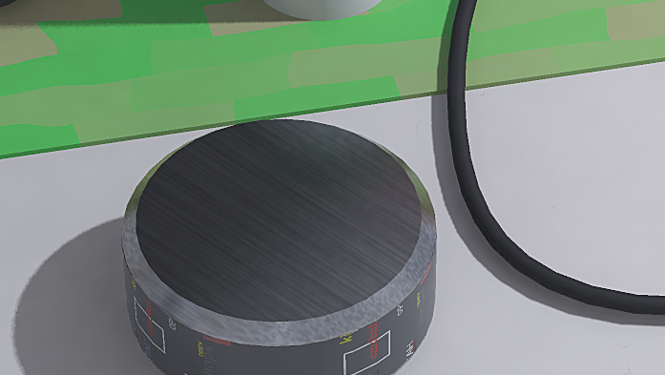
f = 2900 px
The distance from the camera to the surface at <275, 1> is 88.9 cm.
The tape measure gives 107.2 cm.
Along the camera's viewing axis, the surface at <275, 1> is 107.2 cm out.
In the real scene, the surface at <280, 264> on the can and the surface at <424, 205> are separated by 5.4 cm, point to point.
